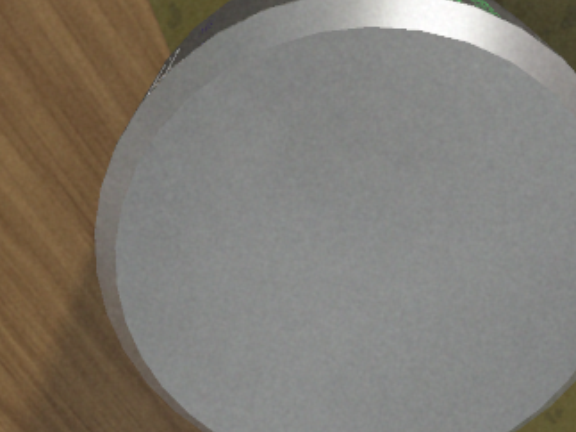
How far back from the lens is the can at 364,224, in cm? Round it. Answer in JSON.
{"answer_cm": 12}

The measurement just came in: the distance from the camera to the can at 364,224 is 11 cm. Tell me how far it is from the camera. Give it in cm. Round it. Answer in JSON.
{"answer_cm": 11}

